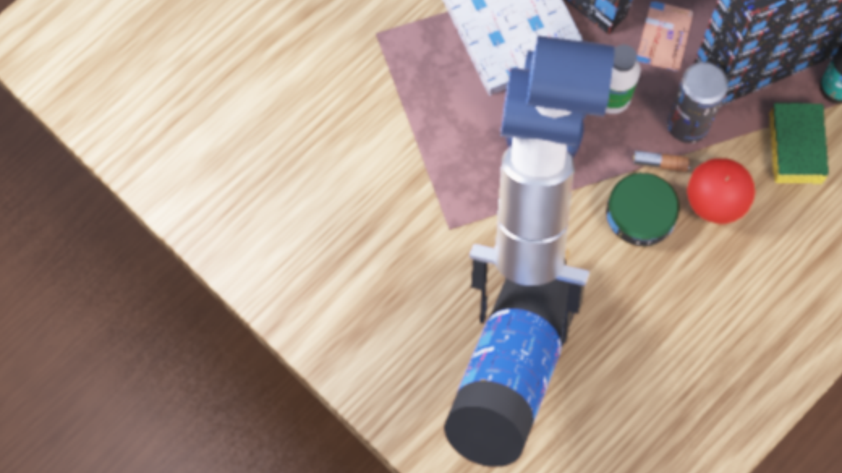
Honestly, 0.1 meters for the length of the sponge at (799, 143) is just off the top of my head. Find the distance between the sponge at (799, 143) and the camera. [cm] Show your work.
Actual span ≈ 9.7 cm
Endpoints: (796, 104), (801, 182)
Span in the image = √((801 − 796)² + (182 − 104)²) = 78 px
Focal length ≈ 1980 px
Distance = focal length × actual span / span in the image = 1980 × 9.7 / 78 = 246.2 cm
